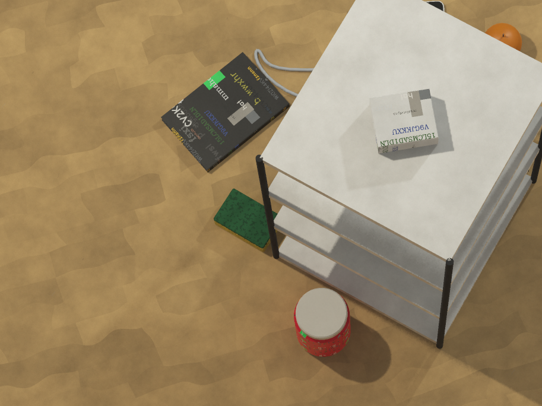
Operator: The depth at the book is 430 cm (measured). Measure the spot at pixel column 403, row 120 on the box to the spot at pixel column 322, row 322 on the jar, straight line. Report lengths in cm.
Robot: Approximately 58 cm.
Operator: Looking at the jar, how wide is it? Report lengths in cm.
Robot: Approximately 10 cm.
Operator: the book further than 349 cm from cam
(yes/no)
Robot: Yes.
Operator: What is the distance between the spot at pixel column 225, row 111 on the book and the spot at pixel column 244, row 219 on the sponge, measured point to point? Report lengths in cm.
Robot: Approximately 23 cm.
